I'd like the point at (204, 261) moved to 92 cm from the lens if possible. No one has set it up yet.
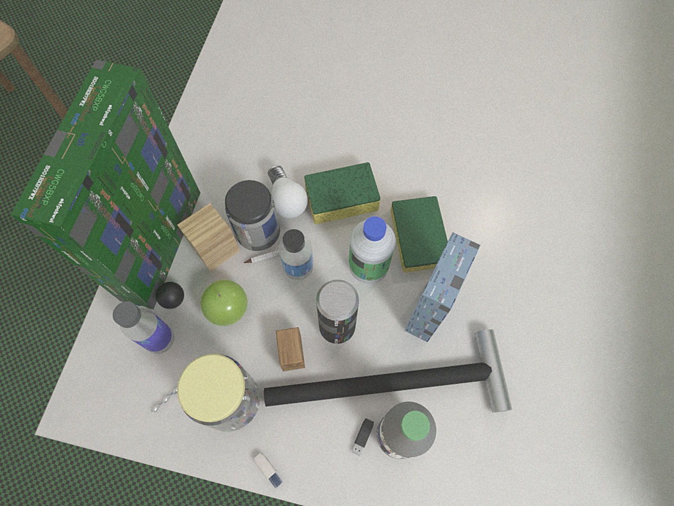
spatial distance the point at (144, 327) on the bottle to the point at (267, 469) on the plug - 24.3 cm
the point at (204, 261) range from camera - 76 cm
